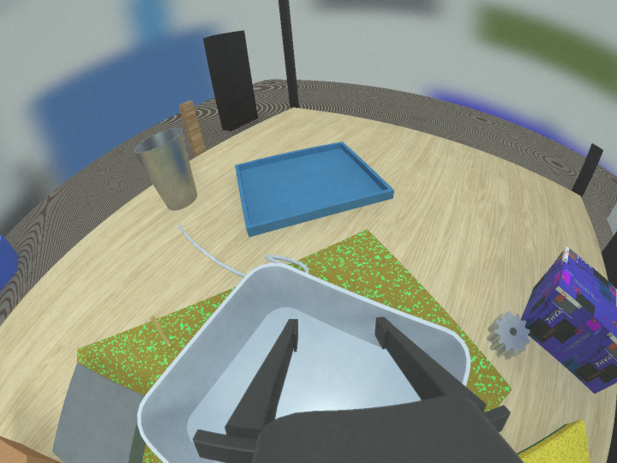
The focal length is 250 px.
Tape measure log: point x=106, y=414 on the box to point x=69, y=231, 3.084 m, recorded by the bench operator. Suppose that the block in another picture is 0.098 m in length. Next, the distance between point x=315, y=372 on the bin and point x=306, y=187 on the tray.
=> I get 0.314 m.
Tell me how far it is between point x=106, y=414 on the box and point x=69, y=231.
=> According to the information above, 3.084 m.
